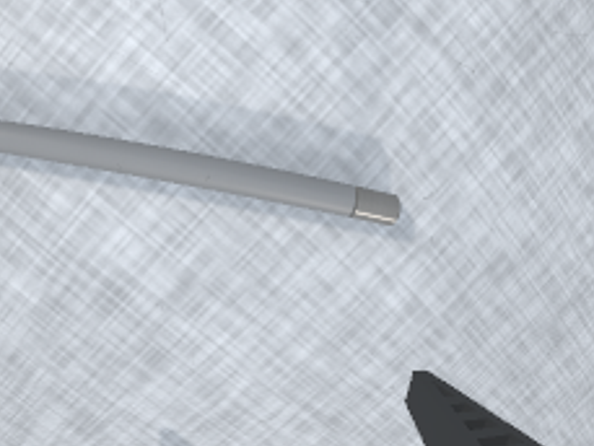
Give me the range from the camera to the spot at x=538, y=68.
around 146 mm
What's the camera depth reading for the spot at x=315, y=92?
around 135 mm
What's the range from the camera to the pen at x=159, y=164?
around 124 mm
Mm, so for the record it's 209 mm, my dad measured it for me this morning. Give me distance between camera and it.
209 mm
